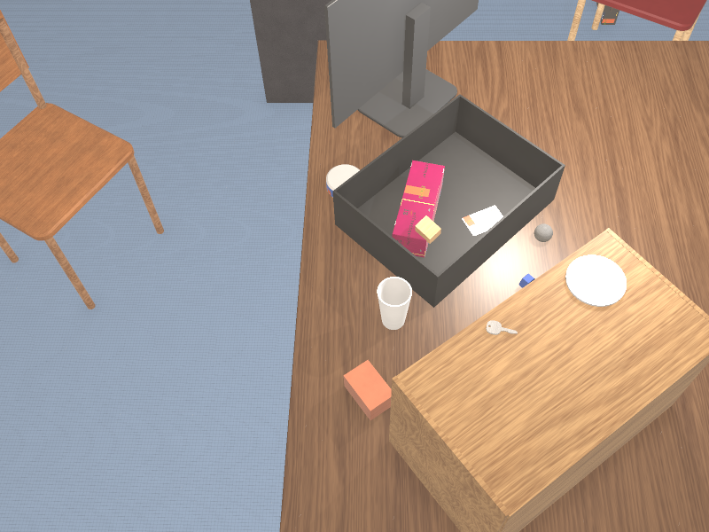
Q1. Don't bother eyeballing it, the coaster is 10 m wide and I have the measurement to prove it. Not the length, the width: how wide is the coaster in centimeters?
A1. It looks closer to 10 centimeters, so I'd double-check that 10 m.

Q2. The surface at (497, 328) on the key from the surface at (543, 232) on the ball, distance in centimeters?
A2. About 47 centimeters

